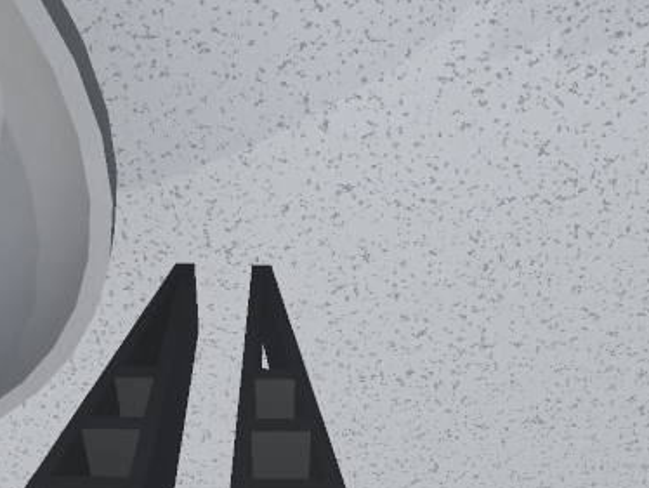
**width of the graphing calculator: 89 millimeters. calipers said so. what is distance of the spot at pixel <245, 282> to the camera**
149 millimeters

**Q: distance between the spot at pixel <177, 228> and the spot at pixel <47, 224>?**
27 millimeters

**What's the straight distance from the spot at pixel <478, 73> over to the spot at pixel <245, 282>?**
64 millimeters

